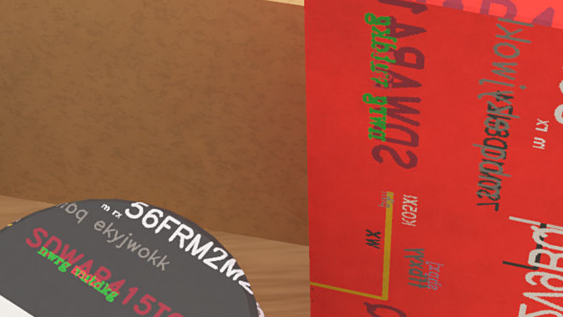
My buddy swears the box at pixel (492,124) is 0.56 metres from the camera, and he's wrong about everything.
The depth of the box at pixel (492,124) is 0.41 metres.
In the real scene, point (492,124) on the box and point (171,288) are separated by 0.082 metres, point to point.
